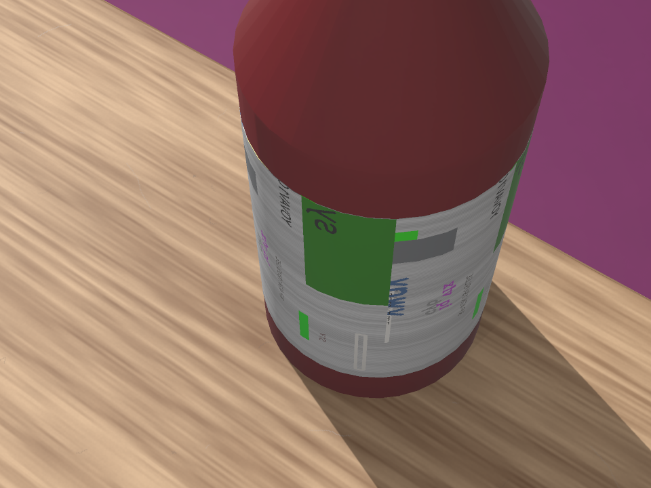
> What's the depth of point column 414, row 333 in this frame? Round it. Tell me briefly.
Roughly 26 centimetres.
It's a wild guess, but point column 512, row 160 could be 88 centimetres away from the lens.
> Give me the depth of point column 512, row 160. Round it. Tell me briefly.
21 centimetres or so.
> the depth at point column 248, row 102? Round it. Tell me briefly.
Roughly 20 centimetres from the viewpoint.
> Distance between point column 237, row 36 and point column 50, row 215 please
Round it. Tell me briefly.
About 14 centimetres.
